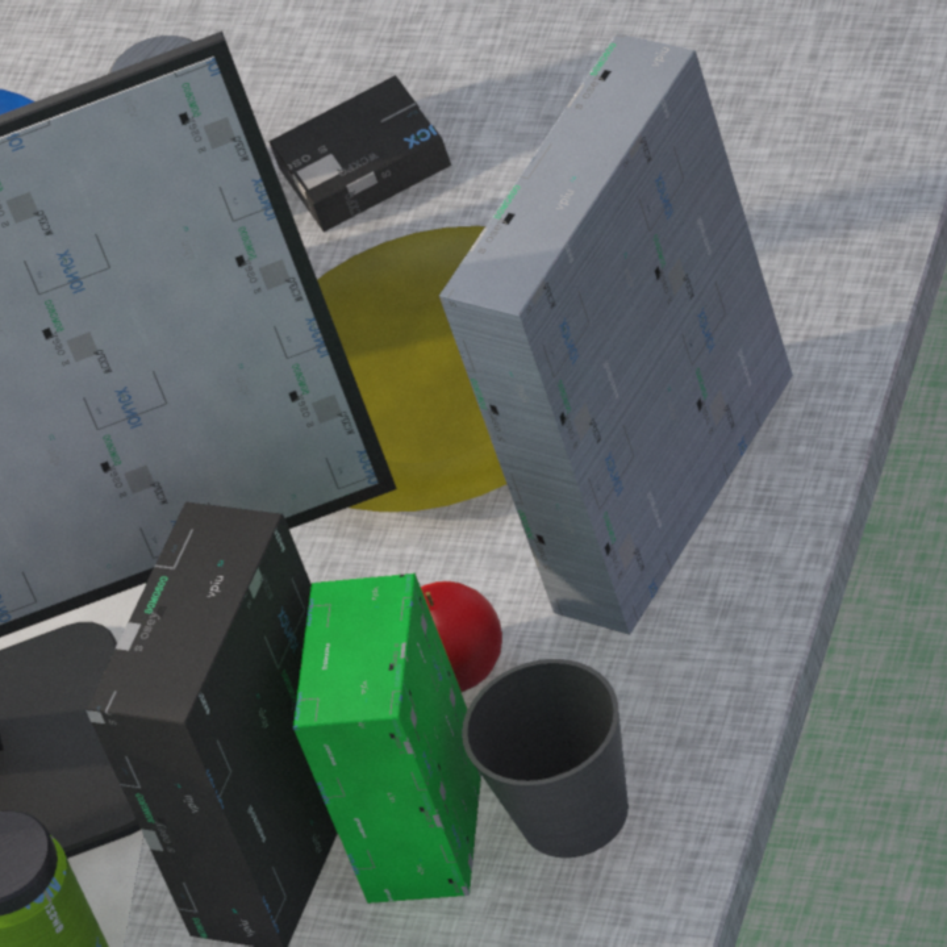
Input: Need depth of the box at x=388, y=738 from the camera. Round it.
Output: The depth is 3.1 metres.
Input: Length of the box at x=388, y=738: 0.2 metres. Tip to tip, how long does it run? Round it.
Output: 0.2 metres.
